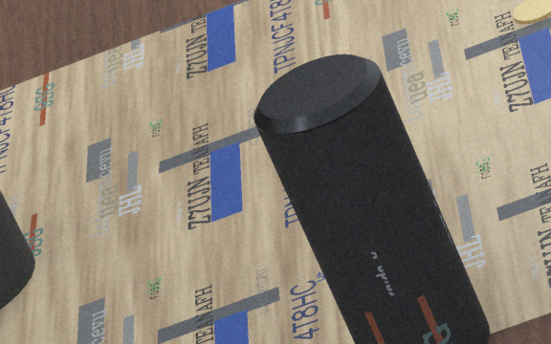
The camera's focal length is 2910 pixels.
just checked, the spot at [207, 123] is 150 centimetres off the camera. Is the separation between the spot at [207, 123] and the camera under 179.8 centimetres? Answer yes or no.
Yes
